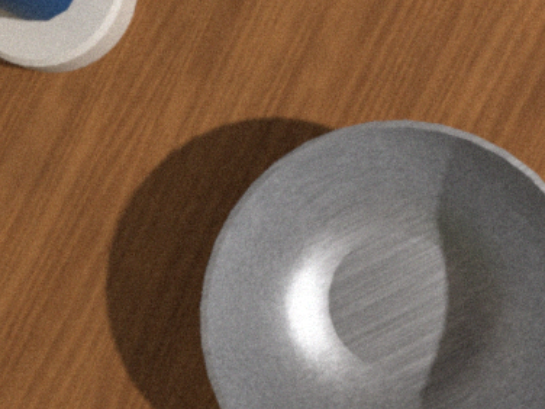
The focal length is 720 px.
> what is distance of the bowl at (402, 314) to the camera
357 mm.
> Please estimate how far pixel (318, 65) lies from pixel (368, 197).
74 mm.
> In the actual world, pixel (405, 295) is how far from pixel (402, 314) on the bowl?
9 mm.
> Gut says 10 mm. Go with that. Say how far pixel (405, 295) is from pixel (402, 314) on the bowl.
9 mm.
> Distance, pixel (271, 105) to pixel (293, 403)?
149 mm.
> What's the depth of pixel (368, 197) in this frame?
351 mm.
